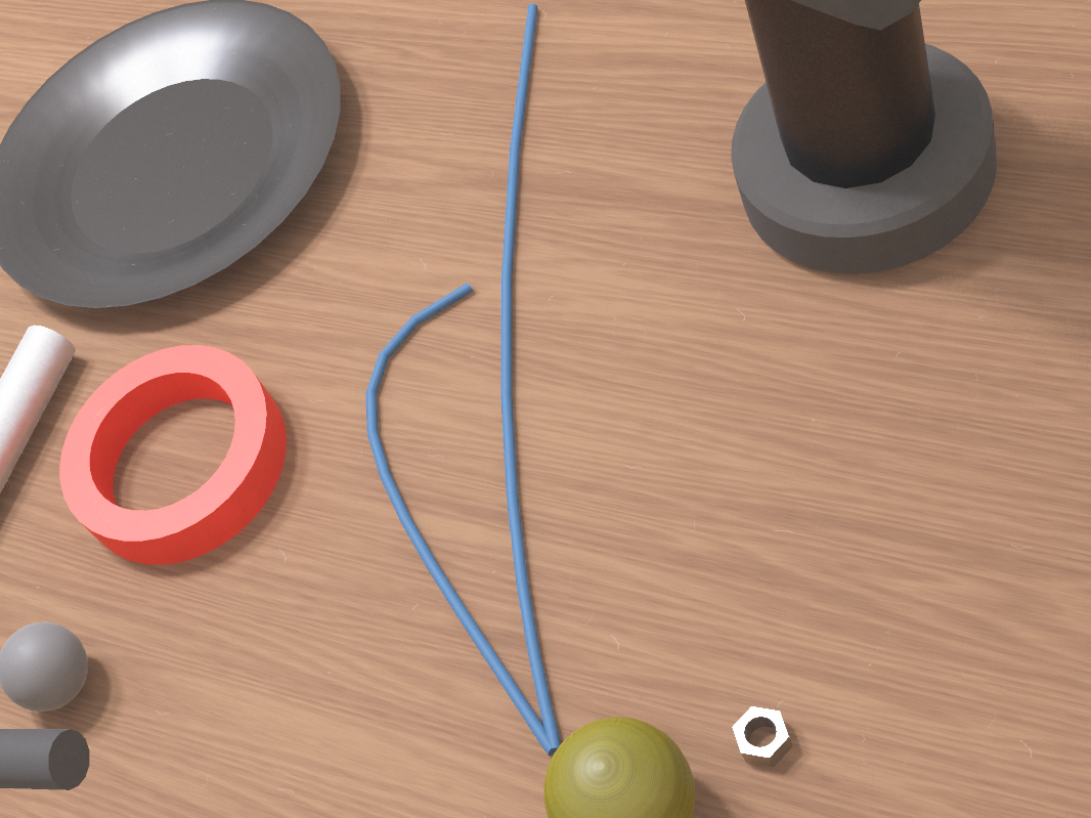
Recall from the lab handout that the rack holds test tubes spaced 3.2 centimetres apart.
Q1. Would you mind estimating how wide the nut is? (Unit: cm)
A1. 1.9

